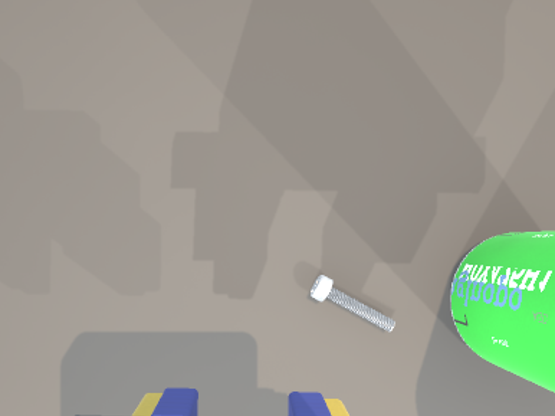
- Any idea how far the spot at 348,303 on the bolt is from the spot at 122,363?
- 9 cm
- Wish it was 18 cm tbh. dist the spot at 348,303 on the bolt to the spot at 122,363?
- 9 cm
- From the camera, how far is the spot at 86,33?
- 18 cm
